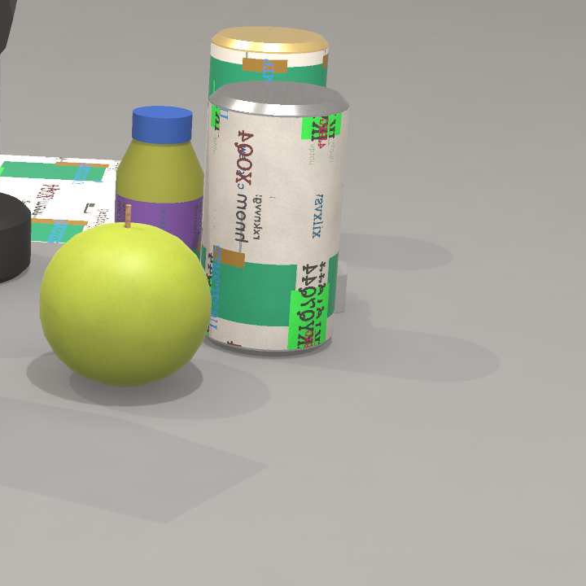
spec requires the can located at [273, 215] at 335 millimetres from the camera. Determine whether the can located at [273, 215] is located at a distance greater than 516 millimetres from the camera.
Yep.
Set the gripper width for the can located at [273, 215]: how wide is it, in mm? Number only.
64
